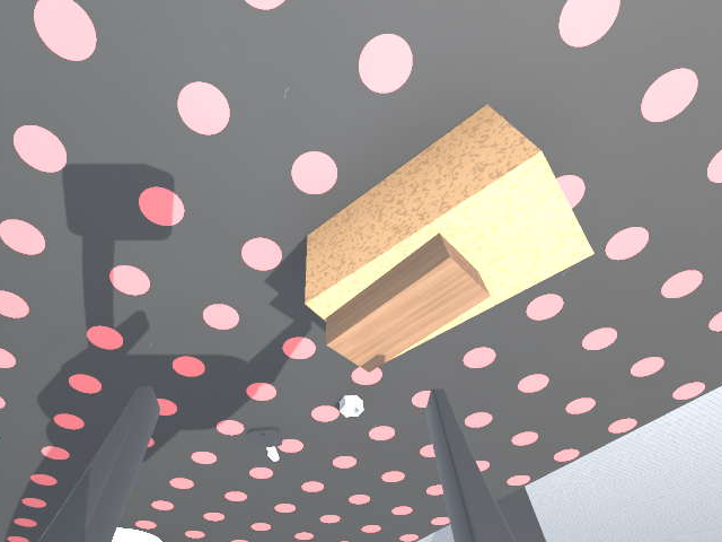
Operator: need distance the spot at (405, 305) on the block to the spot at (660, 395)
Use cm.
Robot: about 30 centimetres
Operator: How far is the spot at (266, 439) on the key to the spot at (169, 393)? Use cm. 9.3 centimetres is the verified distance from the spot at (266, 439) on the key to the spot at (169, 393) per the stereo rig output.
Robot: 9.3 centimetres
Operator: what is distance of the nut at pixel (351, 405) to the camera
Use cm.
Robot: about 30.7 centimetres
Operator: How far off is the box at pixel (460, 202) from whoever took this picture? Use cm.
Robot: about 15.1 centimetres
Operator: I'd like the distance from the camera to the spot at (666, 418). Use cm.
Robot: about 162.4 centimetres
